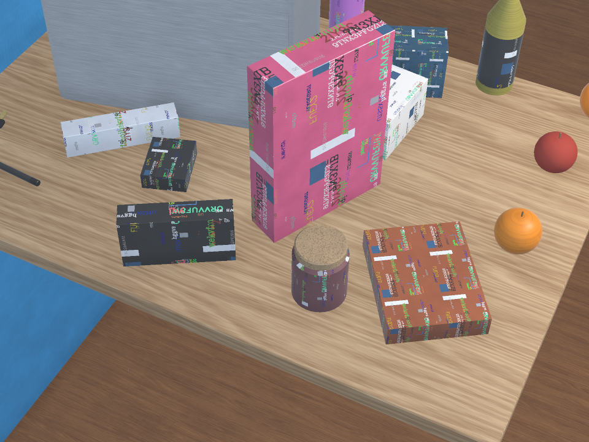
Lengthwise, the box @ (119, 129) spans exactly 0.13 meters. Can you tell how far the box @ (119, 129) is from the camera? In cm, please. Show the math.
Physical span = 13.0 cm (as stated)
Edge pixels: (64, 139), (178, 119)
Apparent span = sqrt((178 - 64)^2 + (139 - 119)^2) = 116 px
Focal length: about 1030 px
Depth = focal length * physical span / apparent span = 1030 * 13.0 / 116 = 115.4 cm
